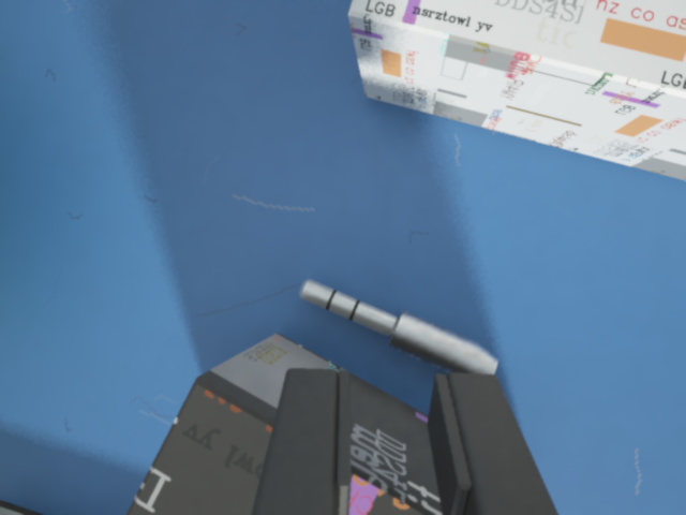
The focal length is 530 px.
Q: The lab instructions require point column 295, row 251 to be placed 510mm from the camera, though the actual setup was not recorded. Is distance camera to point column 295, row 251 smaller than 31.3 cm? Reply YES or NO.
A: YES.
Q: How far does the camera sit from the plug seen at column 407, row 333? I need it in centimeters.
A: Around 15 cm.
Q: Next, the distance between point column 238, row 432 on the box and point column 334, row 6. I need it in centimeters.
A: Roughly 12.9 cm in a straight line.
